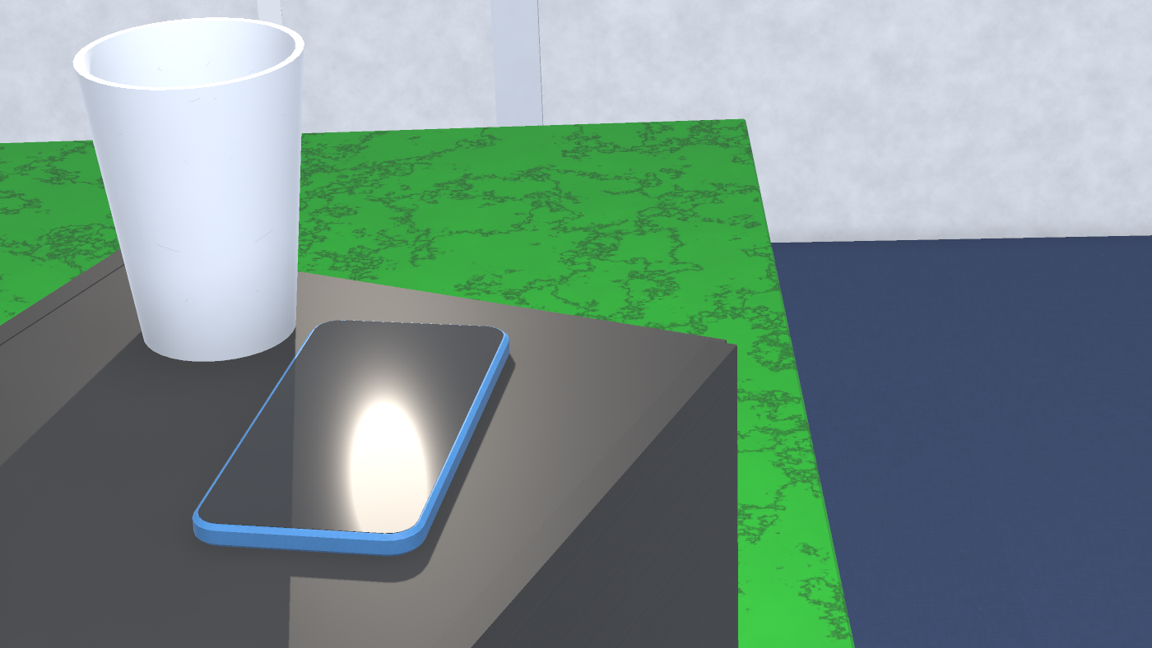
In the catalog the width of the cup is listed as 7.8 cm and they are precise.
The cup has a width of 7.8 cm.
